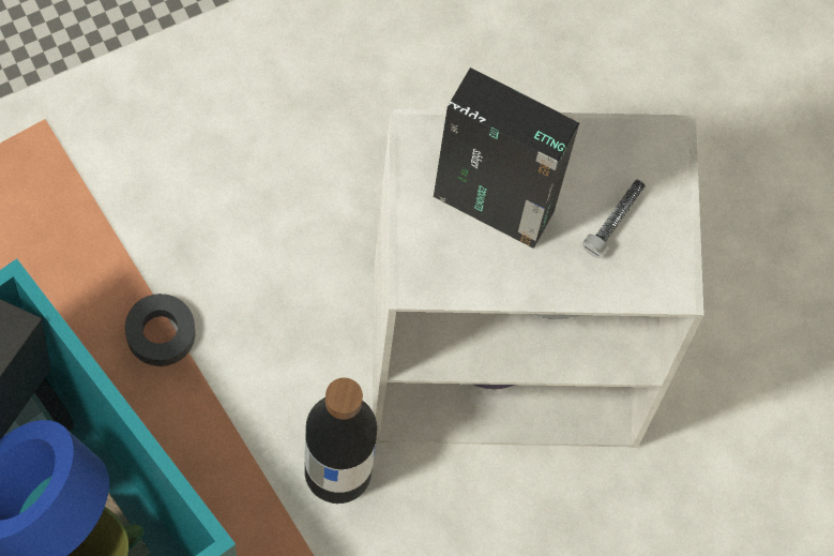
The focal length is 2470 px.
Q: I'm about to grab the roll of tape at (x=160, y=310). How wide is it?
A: 0.06 m
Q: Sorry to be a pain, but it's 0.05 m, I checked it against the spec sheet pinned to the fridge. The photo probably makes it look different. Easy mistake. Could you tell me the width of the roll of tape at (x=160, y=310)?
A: 0.05 m
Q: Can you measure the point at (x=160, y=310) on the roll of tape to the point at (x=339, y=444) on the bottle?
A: 0.22 m
